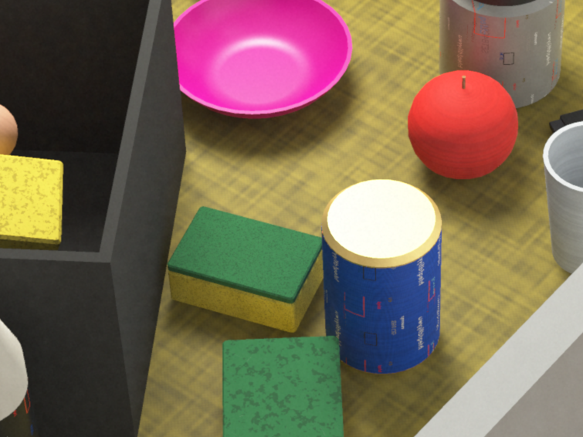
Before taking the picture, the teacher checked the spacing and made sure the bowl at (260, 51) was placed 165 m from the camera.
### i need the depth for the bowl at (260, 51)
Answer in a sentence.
I think there's been a mix-up: it looks like 165 cm, not 165 m.

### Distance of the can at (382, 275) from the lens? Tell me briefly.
Maybe 137 cm.

